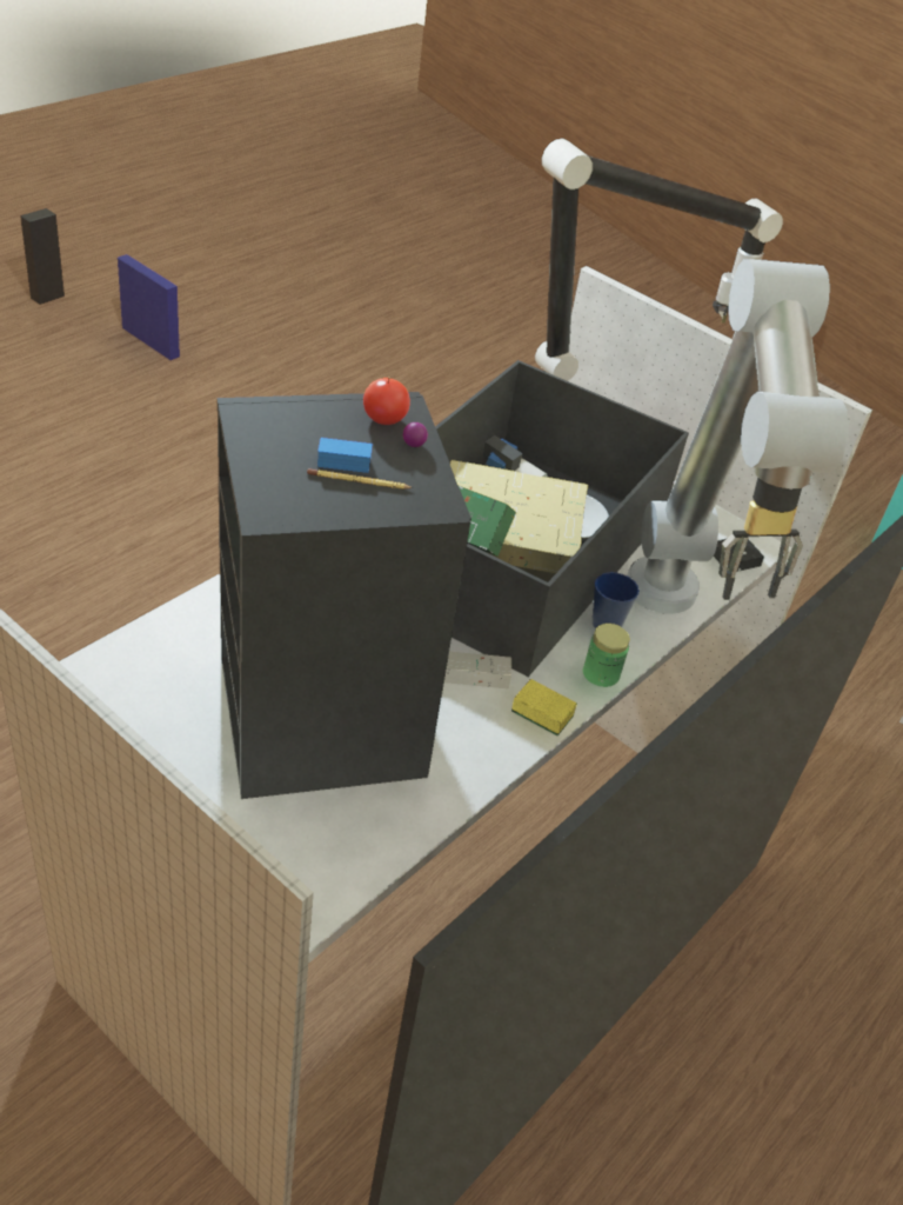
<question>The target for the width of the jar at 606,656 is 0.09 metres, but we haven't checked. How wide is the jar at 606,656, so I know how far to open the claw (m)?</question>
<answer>0.07 metres</answer>
